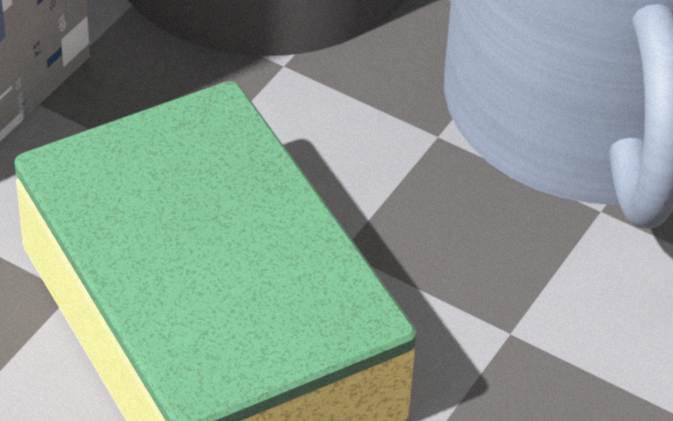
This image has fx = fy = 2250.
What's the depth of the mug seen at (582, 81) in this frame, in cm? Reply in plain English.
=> The camera sees the mug seen at (582, 81) at a depth of 54.2 centimeters.
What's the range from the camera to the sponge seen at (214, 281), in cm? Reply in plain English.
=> The distance between the lens and the sponge seen at (214, 281) is 50.7 centimeters.
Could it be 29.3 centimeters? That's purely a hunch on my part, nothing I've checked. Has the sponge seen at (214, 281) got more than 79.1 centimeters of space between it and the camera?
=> nope
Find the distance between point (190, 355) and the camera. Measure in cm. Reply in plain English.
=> Relative to the camera, point (190, 355) sits at a depth of 49.2 centimeters.
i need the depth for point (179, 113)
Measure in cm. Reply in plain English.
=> Point (179, 113) has a depth from the camera of 54.2 centimeters.
